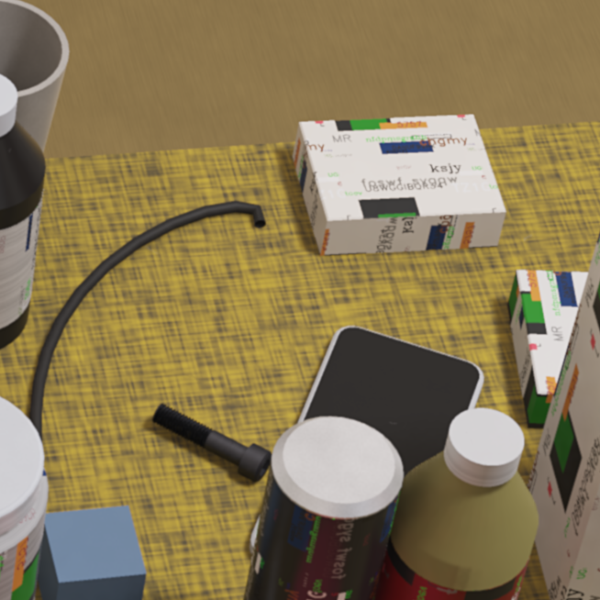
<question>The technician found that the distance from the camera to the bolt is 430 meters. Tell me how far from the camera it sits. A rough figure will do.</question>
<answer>I think there's been a mix-up: it looks like 1.5 meters, not 430 meters.</answer>
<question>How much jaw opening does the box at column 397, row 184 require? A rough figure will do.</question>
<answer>about 0.1 meters</answer>
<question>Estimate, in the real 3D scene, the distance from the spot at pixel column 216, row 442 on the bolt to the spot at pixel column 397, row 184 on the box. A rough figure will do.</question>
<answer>about 0.2 meters</answer>
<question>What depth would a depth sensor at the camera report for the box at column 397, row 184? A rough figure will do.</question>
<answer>about 1.6 meters</answer>
